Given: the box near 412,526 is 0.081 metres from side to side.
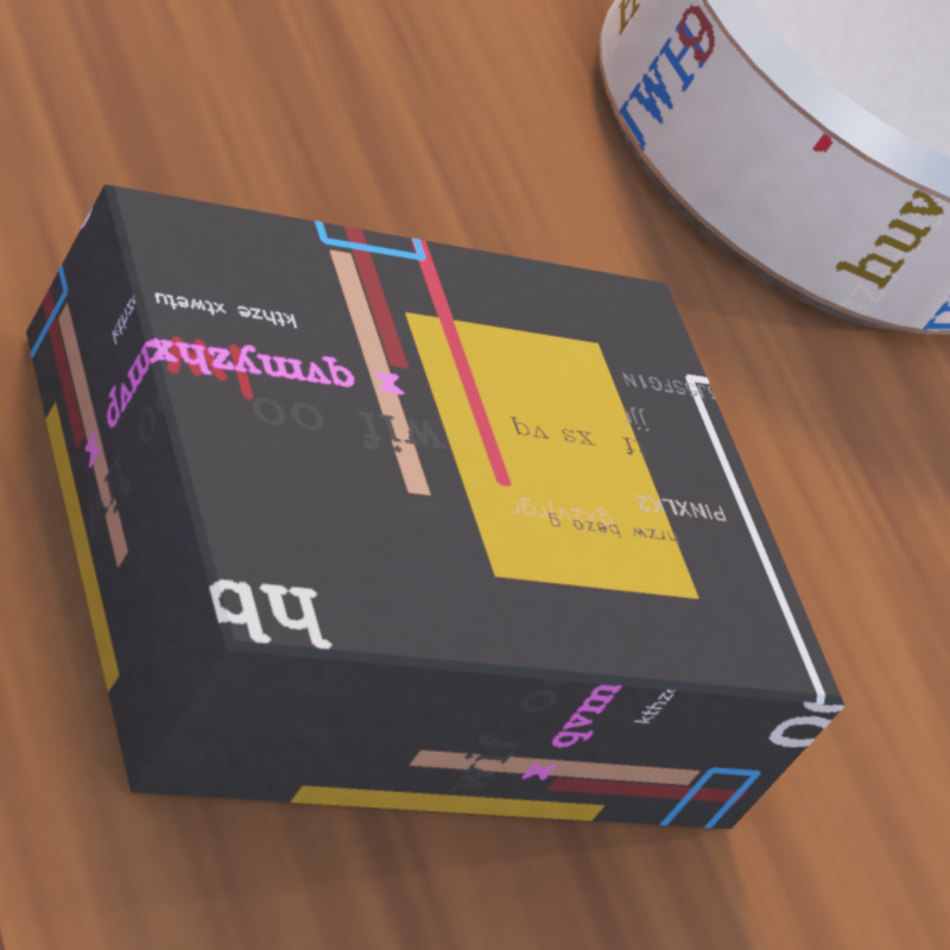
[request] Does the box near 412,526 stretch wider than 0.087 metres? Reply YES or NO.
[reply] NO
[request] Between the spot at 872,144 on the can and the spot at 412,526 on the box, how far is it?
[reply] I get 0.122 metres.
